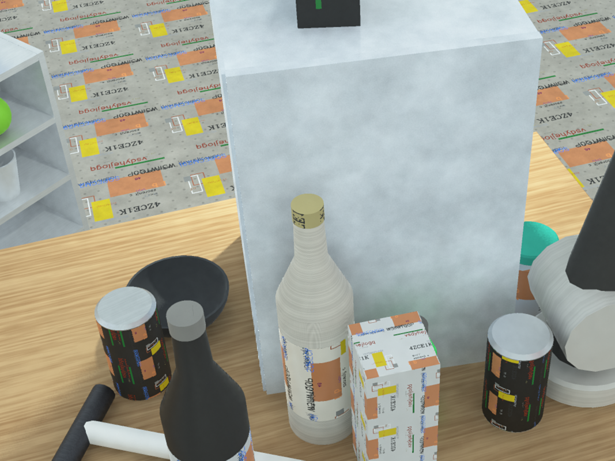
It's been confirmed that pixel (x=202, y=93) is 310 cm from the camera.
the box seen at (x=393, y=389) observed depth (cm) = 93
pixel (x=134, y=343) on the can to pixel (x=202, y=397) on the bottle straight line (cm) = 25
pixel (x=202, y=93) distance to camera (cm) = 310
